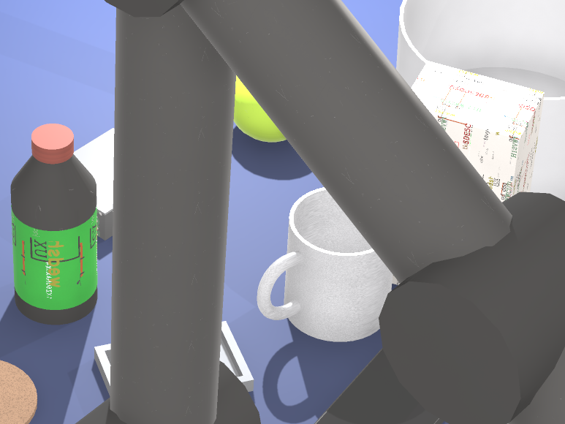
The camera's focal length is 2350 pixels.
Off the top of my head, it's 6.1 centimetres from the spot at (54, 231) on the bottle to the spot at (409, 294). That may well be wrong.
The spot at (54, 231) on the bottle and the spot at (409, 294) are 60.9 centimetres apart.
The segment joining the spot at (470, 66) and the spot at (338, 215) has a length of 29.7 centimetres.
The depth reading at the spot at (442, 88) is 170.5 centimetres.
